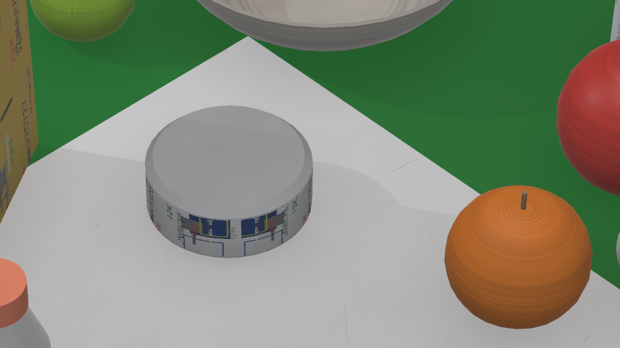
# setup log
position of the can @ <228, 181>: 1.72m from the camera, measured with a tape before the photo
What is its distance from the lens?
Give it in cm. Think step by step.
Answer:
Depth ≈ 172.0 cm, as given
So the depth is 172.0 cm.
